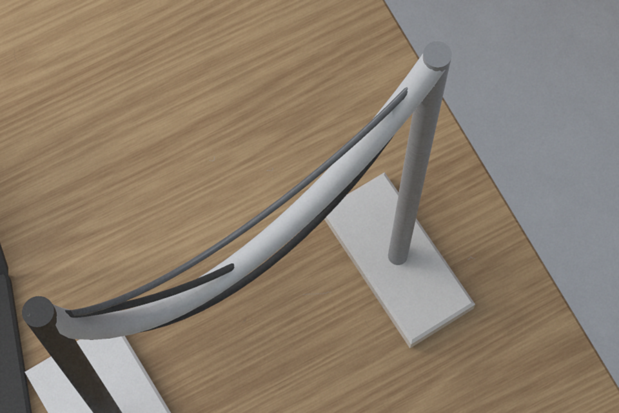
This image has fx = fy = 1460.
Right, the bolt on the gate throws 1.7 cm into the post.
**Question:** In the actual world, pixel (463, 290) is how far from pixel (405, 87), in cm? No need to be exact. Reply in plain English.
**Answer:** Straight-line distance, pixel (463, 290) to pixel (405, 87): 30 cm.

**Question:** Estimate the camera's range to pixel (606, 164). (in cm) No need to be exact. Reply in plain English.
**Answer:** The depth of pixel (606, 164) is 184 cm.

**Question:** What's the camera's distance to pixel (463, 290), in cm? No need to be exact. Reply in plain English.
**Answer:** Pixel (463, 290) is at a depth of 95 cm.

